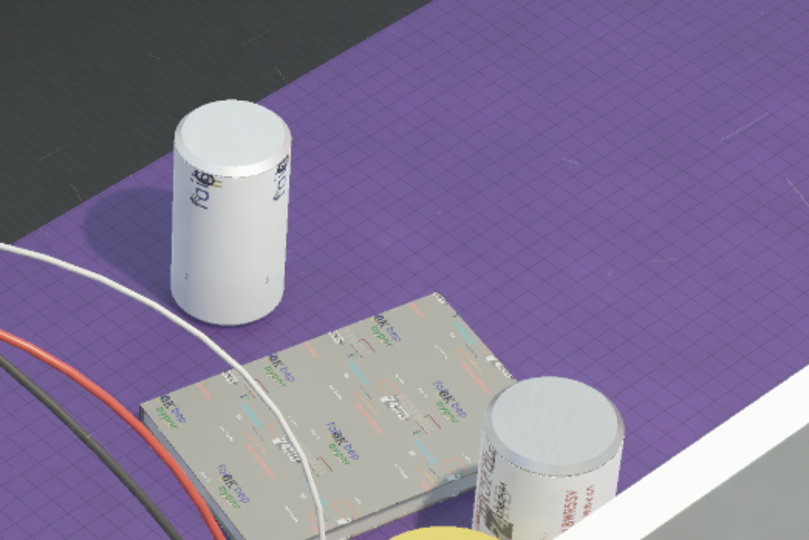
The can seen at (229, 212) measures 0.06 m across.
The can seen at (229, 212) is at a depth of 2.14 m.
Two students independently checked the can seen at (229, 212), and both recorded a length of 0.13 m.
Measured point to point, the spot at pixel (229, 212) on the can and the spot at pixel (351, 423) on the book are 0.13 m apart.
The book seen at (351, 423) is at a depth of 2.1 m.
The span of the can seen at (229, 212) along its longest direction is 0.13 m.
